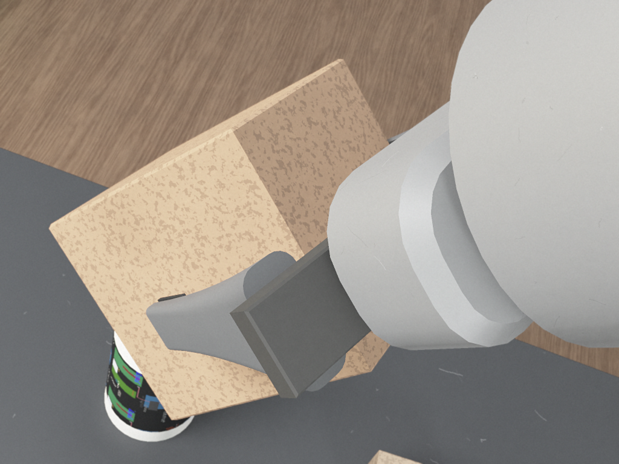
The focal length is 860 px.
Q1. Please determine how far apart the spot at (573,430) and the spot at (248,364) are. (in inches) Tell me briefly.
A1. approx 20.7 inches

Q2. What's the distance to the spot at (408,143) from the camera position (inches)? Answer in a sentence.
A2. The spot at (408,143) sits about 6 inches away.

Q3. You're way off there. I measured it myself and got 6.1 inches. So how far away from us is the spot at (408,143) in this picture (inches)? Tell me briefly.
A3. From what you told me, 6.1 inches.

